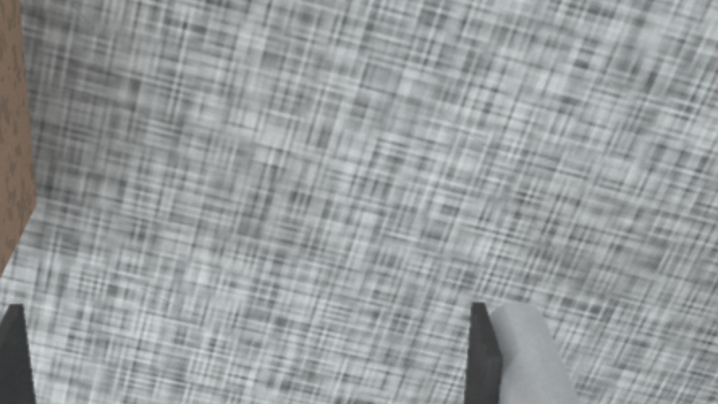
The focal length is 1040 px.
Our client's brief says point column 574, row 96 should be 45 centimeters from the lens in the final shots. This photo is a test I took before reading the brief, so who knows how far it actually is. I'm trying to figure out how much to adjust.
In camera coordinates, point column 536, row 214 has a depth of 24 centimeters.
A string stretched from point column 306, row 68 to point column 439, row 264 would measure 6 centimeters.
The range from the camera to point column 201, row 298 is 24 centimeters.
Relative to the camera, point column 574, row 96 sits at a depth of 23 centimeters.
